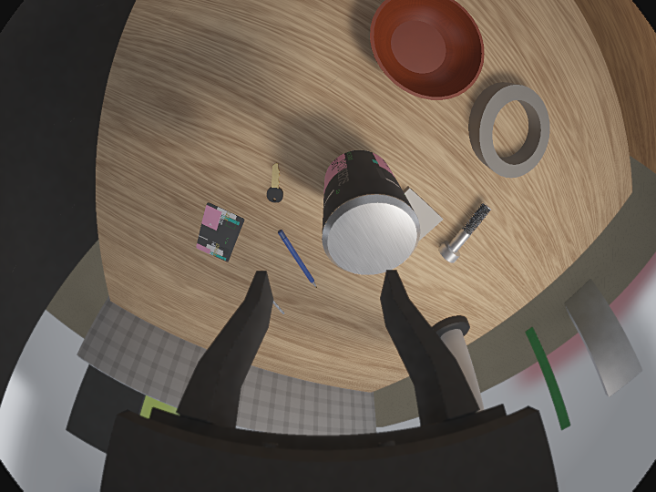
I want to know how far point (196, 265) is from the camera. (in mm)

344 mm

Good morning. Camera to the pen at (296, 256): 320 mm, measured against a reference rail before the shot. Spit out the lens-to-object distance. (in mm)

320 mm

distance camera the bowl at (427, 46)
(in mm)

160 mm

